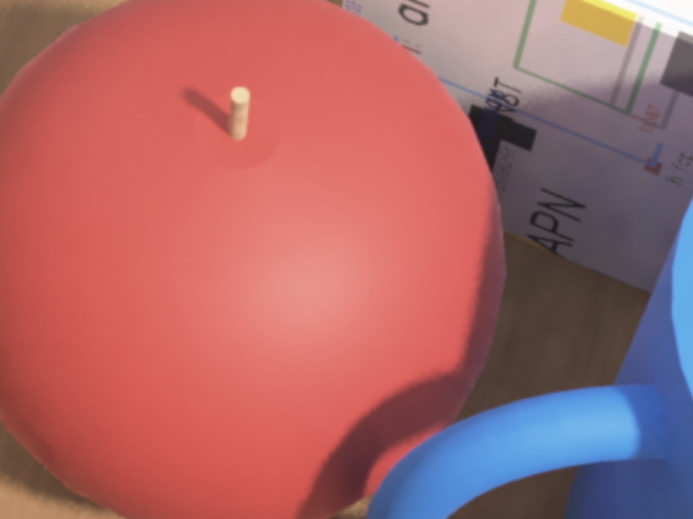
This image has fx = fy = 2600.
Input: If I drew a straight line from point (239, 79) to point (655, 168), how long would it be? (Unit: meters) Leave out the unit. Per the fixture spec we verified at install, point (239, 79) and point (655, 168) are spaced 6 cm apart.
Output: 0.06
